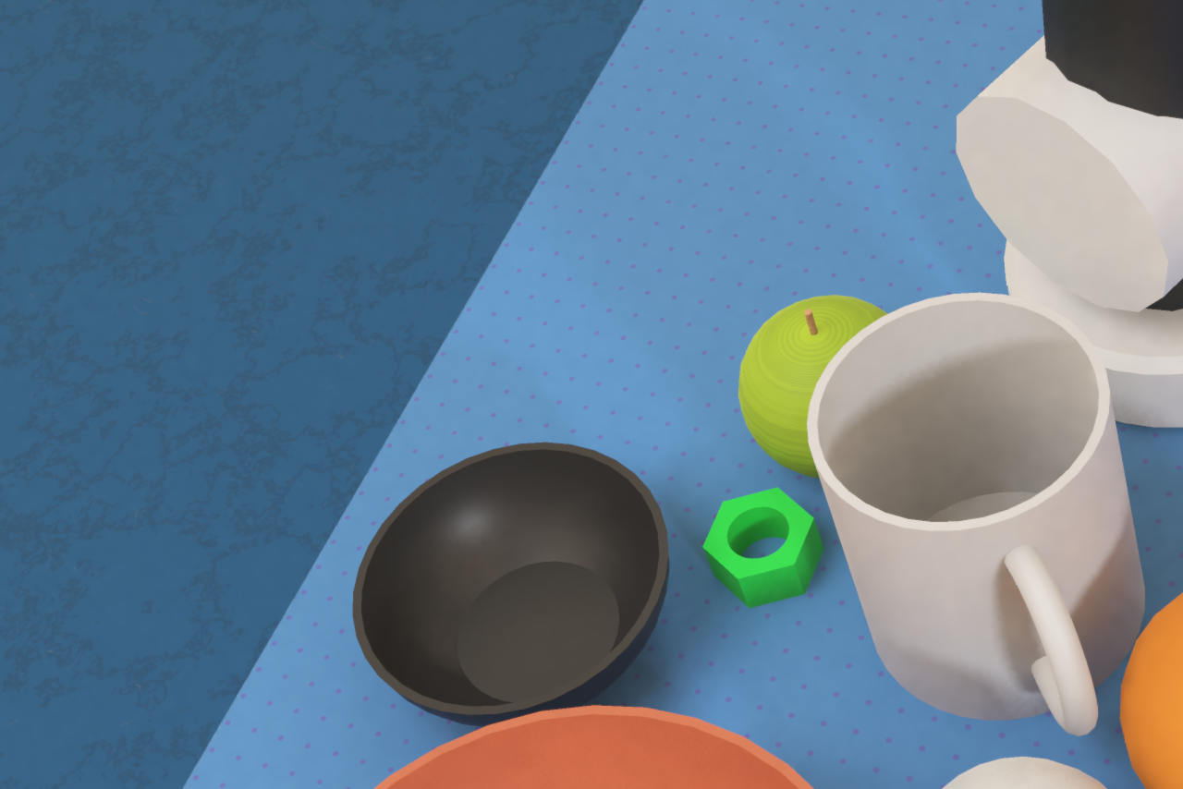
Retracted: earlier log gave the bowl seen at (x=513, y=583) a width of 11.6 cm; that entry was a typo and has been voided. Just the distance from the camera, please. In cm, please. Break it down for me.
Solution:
Real size ≈ 10.4 cm
Edge pixels: (353, 616), (667, 550)
Size in pixels = √((667 - 353)² + (616 - 550)²) = 321 px
Focal length ≈ 2480 px
Depth = focal length × real size / size in pixels = 2480 × 10.4 / 321 = 80.3 cm
